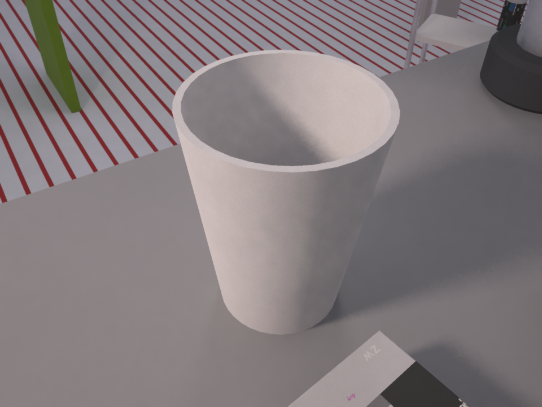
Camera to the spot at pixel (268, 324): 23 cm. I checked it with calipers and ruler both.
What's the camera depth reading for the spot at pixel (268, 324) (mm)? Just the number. 230
